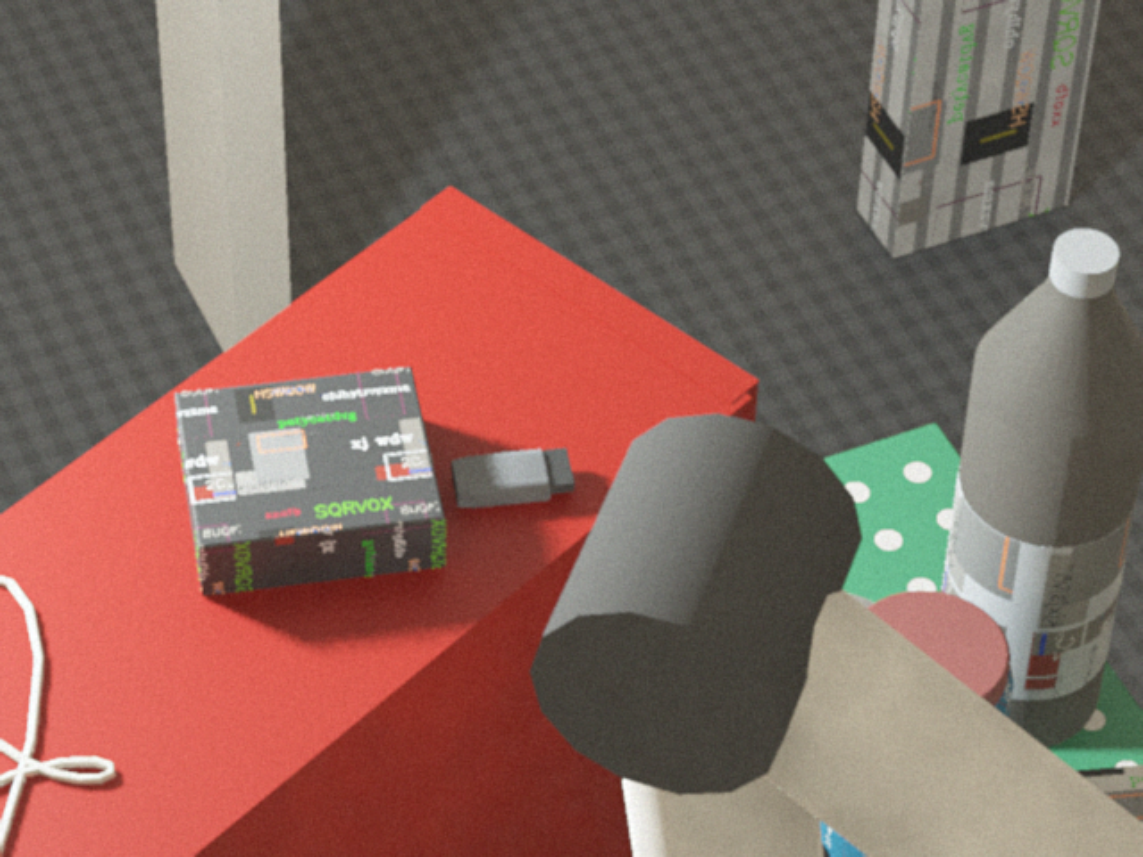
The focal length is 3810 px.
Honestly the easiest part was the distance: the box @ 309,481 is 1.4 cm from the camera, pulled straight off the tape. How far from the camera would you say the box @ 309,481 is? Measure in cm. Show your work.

1.4 cm can't be right, so I'll go by the picture.
Actual span ≈ 8.9 cm
Opposite edges: (186, 494), (433, 465)
Span in pixels = √((433 - 186)² + (494 - 465)²) = 249 px
Depth = focal length · actual span / span in pixels = 3810 · 8.9 / 249 = 136.2 cm
